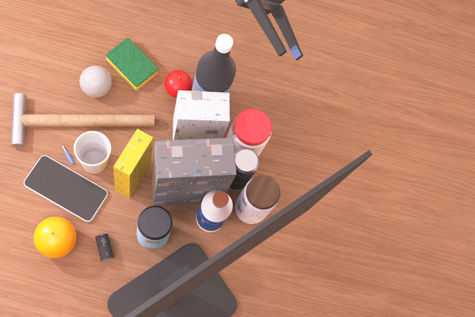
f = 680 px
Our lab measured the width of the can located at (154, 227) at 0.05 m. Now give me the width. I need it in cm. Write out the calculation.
True size = 5.0 cm (from the question)
So the width is 5.0 cm.
